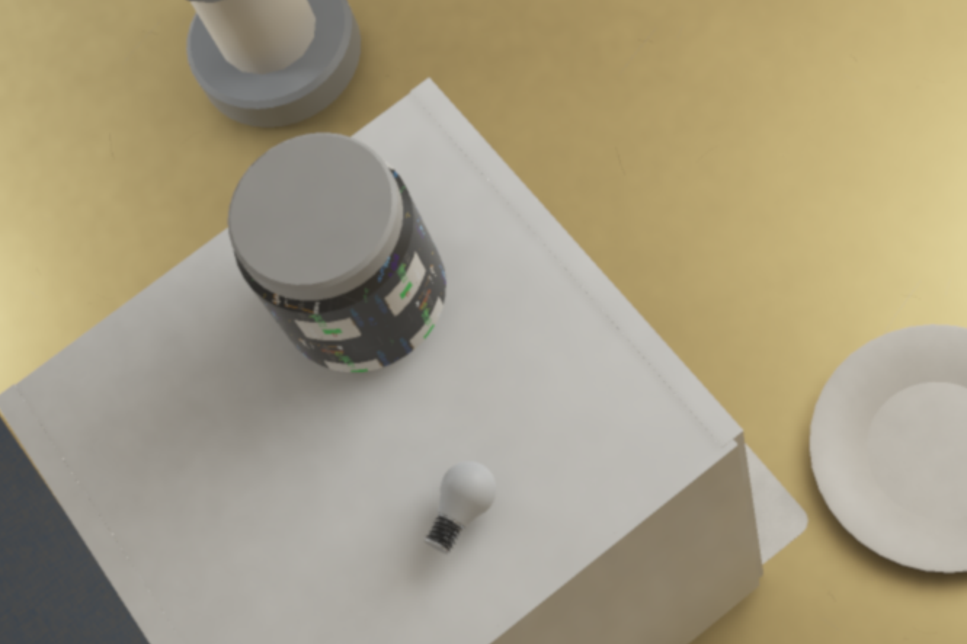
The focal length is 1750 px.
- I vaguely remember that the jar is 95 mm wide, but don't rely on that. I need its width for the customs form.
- ~80 mm
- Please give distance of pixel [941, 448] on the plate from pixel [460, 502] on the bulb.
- ~388 mm
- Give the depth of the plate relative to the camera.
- ~1055 mm
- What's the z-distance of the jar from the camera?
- ~764 mm
